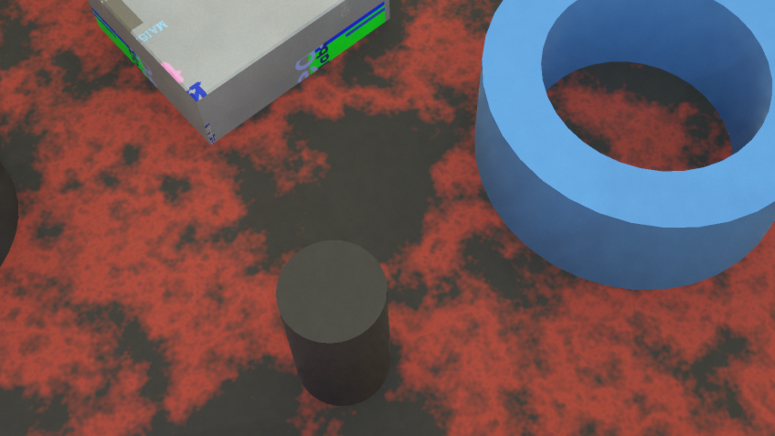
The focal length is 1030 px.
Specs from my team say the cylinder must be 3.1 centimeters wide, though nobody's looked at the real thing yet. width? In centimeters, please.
About 3 centimeters.

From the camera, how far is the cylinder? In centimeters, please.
About 28.1 centimeters.

